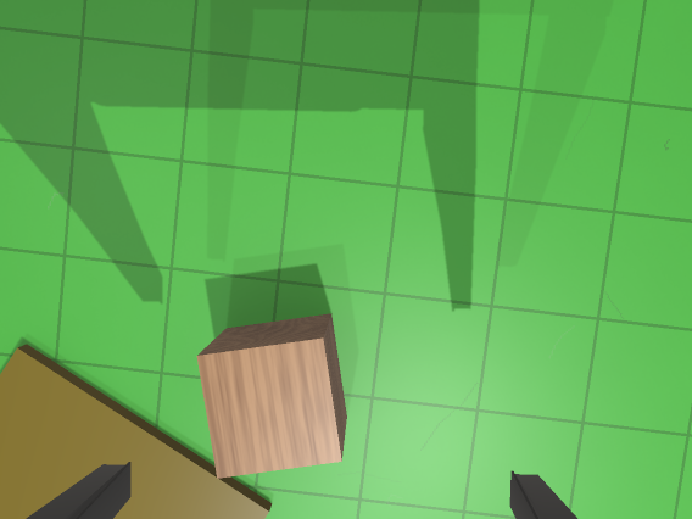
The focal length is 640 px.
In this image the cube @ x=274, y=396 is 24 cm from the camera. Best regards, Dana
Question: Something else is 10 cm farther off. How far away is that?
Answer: 34 cm

